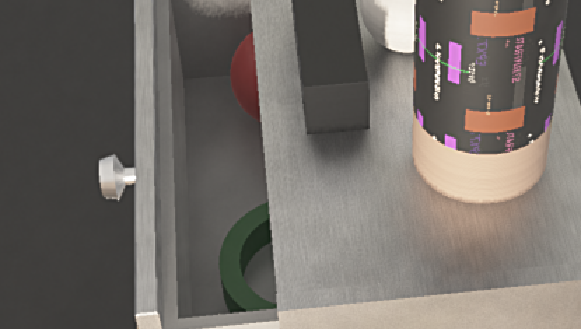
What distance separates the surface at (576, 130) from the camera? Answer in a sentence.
Measured from the camera, the surface at (576, 130) is 75.1 cm away.
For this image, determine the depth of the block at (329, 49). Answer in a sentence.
The distance from the camera to the block at (329, 49) is 75.1 cm.
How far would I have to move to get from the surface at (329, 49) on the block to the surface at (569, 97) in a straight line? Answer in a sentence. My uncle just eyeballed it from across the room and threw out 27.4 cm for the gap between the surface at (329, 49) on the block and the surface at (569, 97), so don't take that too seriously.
The 3D distance between the surface at (329, 49) on the block and the surface at (569, 97) comes to 14.4 cm.
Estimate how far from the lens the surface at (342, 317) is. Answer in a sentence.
The range from the camera to the surface at (342, 317) is 68.7 cm.
